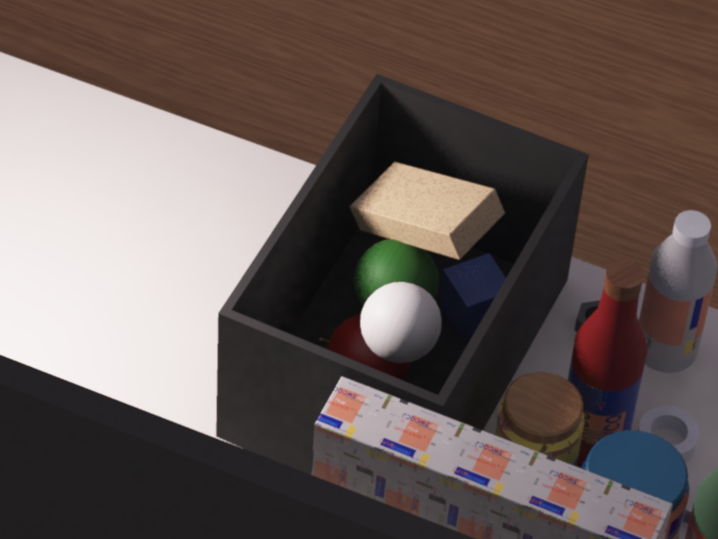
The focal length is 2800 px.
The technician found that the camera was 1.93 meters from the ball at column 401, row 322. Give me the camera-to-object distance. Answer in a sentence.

The range from the camera to the ball at column 401, row 322 is 1.93 meters.

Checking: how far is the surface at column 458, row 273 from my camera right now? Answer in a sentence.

The camera depth at the surface at column 458, row 273 is 2.07 meters.

